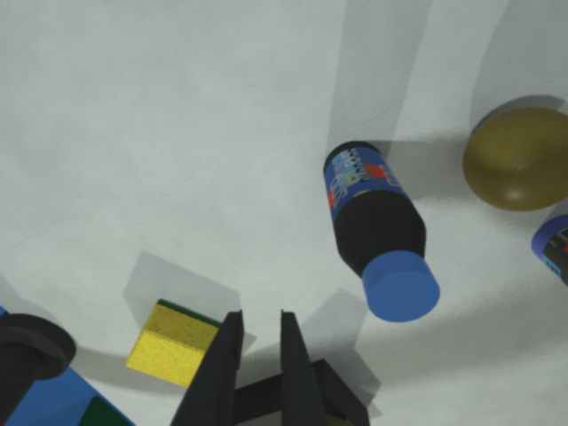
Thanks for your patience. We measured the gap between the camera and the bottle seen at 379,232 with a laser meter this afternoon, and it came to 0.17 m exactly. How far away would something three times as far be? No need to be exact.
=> 0.51 m
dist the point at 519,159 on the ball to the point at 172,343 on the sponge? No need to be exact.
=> Approx. 0.34 m
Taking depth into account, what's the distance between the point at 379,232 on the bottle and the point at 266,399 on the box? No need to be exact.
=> Approx. 0.34 m
